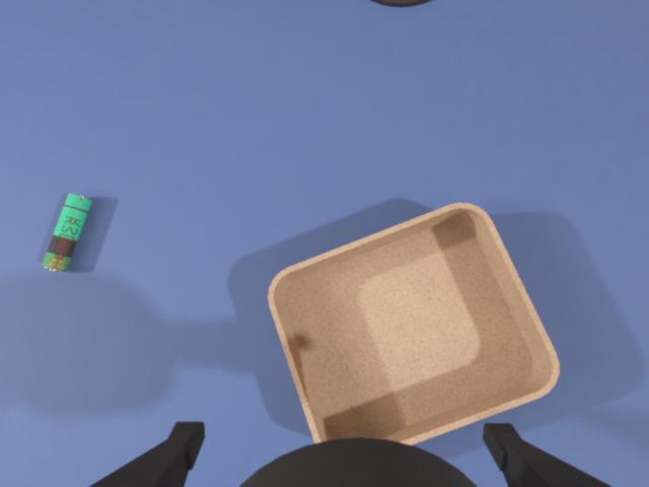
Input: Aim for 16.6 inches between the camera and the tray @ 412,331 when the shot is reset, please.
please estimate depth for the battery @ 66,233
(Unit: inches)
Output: Approx. 10.9 inches.
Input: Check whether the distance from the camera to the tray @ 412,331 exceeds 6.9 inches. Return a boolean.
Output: True
